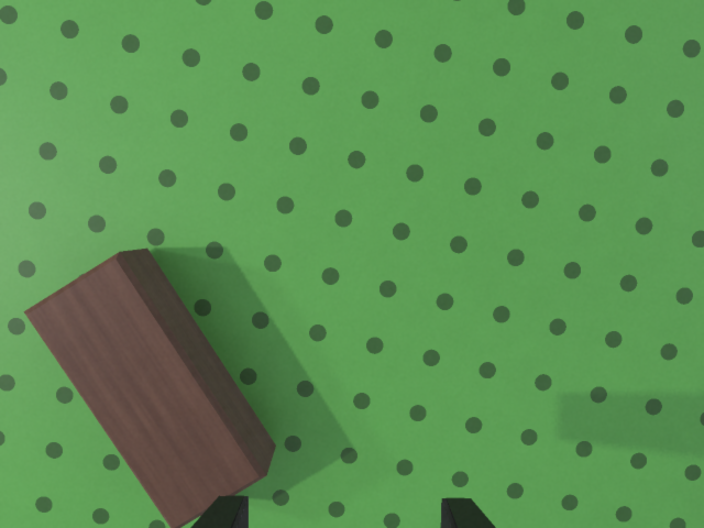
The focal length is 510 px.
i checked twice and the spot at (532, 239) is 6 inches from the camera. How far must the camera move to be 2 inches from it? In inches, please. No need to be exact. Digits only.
4

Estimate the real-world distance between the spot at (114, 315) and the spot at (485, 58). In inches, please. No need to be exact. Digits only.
5

